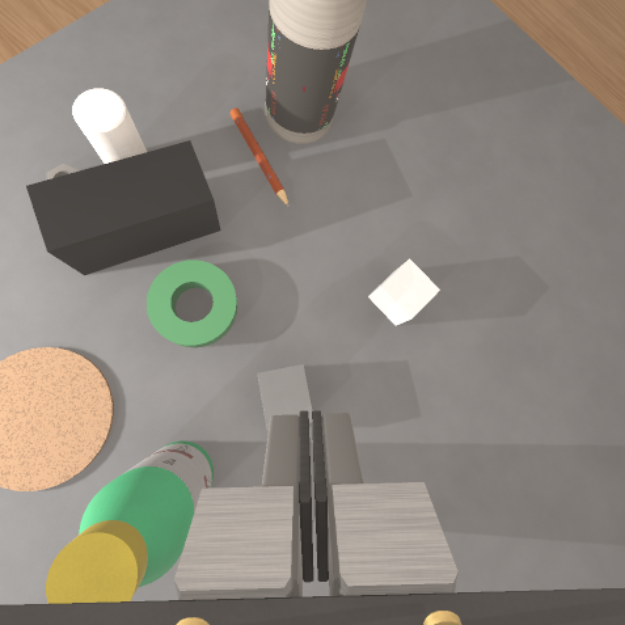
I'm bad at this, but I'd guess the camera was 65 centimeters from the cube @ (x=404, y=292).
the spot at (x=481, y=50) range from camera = 40 centimeters.
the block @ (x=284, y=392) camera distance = 28 centimeters.
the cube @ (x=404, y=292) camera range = 30 centimeters.
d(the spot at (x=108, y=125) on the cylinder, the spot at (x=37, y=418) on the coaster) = 21 centimeters.
